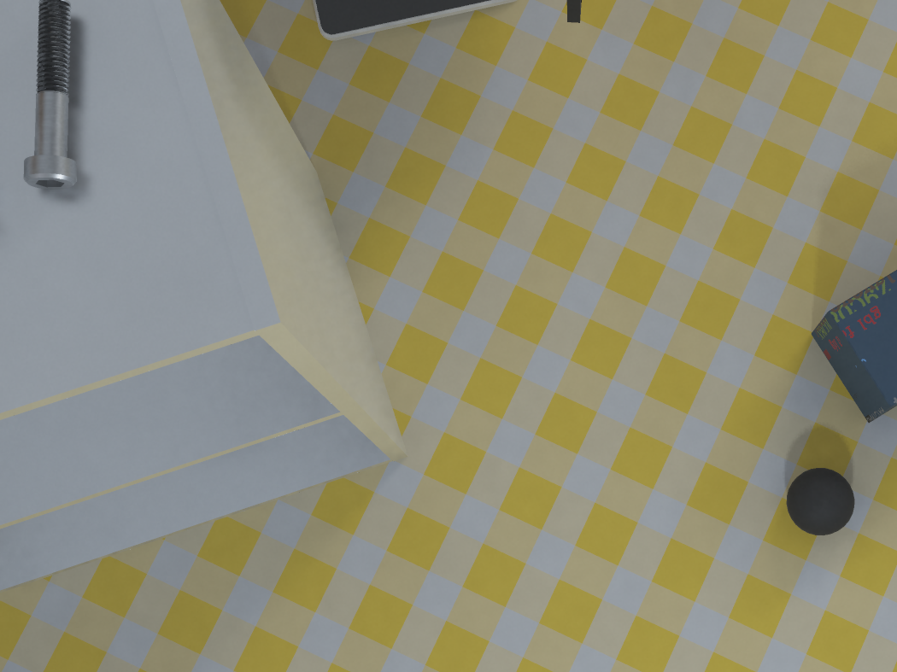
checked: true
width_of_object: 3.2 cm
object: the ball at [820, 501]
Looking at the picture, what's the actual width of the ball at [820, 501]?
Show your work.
Real size = 3.2 cm (given)
Answer: 3.2 cm
